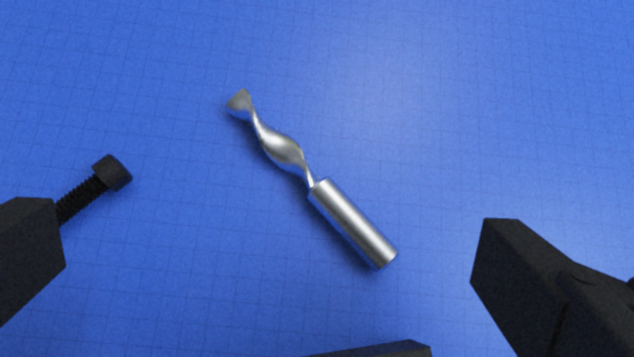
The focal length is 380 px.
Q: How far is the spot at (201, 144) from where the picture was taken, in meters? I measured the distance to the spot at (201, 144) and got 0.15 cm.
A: 0.15 cm can't be right. It looks like about 0.149 m.
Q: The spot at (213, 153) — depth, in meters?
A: 0.149 m.
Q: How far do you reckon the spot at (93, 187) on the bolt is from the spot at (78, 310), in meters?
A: 0.041 m.
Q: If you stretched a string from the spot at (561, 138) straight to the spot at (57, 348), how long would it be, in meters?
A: 0.205 m.
